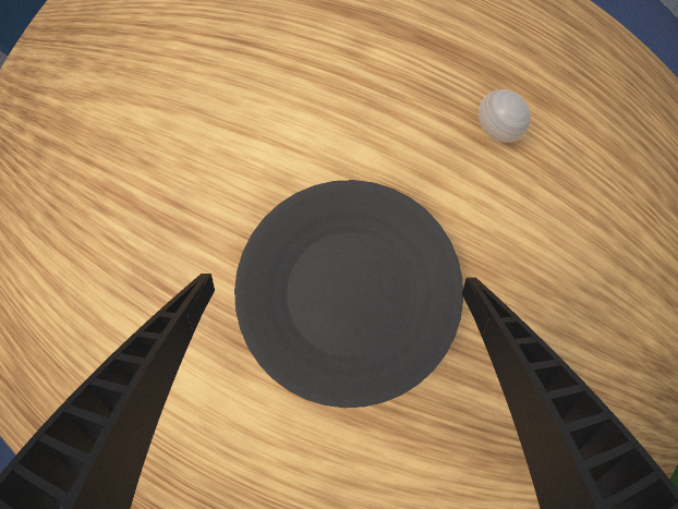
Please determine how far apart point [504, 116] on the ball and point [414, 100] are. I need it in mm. around 74 millimetres
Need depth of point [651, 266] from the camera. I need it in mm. around 221 millimetres
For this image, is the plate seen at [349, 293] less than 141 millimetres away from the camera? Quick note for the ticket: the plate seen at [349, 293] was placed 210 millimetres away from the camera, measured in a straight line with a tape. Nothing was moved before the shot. no
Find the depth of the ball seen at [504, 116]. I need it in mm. around 184 millimetres
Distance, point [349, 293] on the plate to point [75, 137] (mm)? around 305 millimetres
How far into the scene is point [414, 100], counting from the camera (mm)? around 222 millimetres
